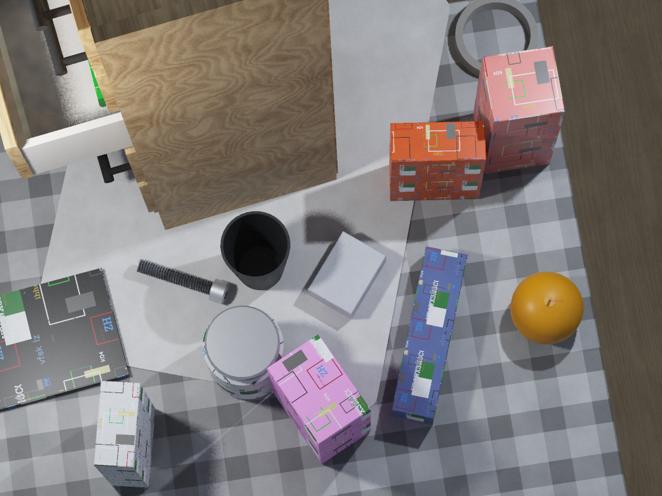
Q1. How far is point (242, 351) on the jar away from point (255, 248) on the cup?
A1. 0.18 m

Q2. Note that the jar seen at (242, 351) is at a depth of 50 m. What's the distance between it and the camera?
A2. I think there's been a mix-up: it looks like 2.34 m, not 50 m.

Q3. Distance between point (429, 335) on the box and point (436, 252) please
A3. 0.09 m

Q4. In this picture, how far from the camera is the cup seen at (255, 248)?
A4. 2.47 m

